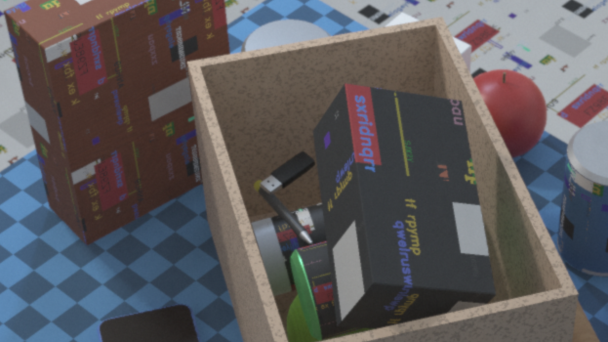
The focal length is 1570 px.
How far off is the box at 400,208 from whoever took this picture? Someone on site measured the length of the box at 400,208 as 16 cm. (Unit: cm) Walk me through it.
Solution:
Real span = 16.0 cm (as stated)
Edge pixels: (388, 90), (417, 319)
Apparent span = √((417 - 388)² + (319 - 90)²) = 231 px
Distance = focal length · real span / apparent span = 1570 · 16.0 / 231 = 108.7 cm
